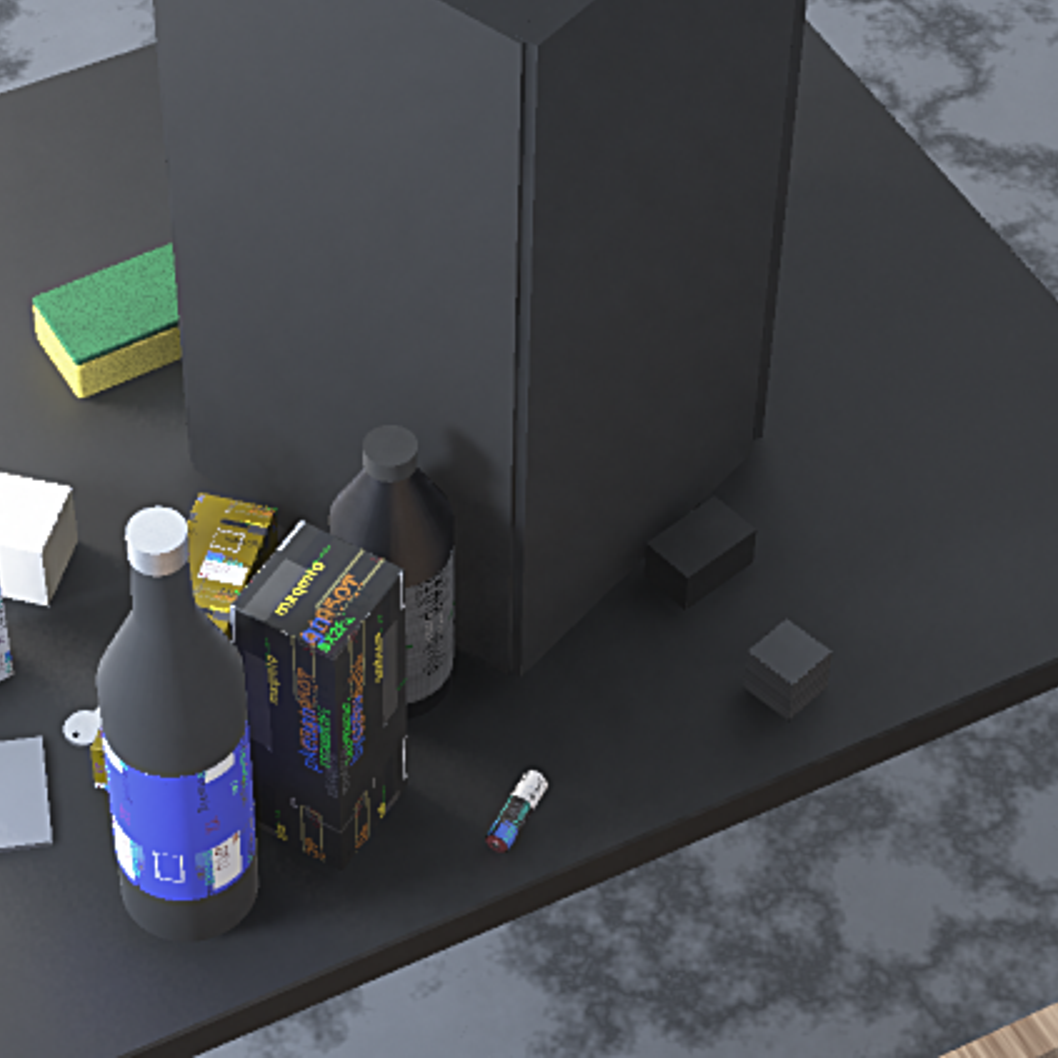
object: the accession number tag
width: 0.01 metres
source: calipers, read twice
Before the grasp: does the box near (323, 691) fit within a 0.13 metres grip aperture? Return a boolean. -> true
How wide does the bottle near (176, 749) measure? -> around 0.07 metres
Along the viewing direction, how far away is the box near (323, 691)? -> around 1.73 metres
